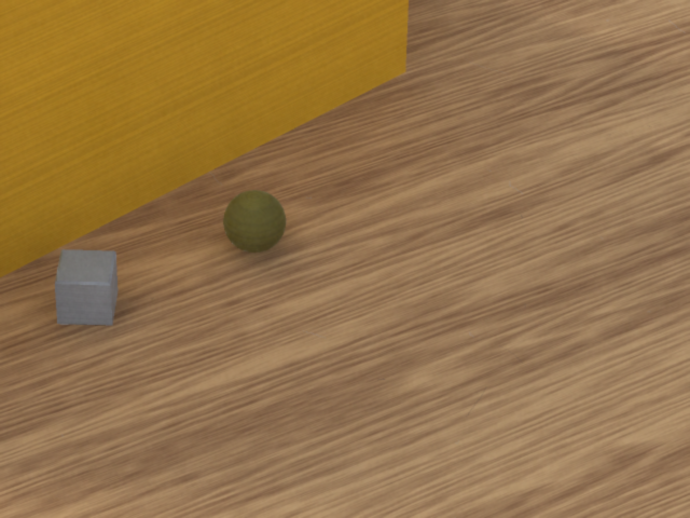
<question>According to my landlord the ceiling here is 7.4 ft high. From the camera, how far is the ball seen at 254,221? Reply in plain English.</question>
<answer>I'd estimate 4.9 ft.</answer>
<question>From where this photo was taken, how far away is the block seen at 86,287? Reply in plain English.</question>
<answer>Depth: 4.7 ft.</answer>
